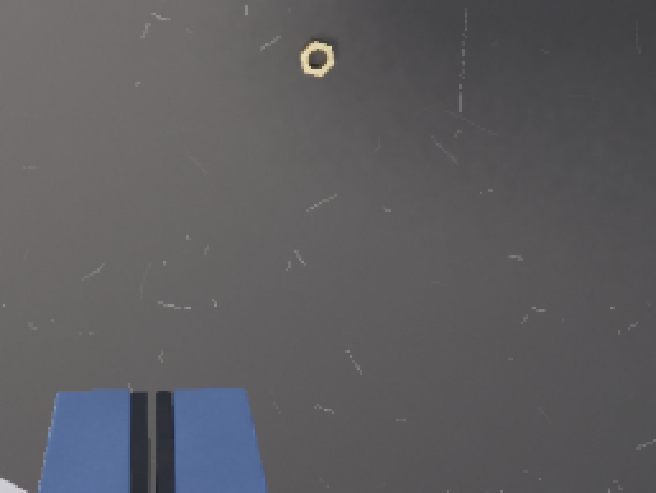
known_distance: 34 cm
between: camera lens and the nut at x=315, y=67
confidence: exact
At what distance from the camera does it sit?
34 cm
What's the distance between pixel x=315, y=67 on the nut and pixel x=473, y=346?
roughly 12.6 cm
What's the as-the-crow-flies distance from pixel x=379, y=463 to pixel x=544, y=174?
roughly 13 cm
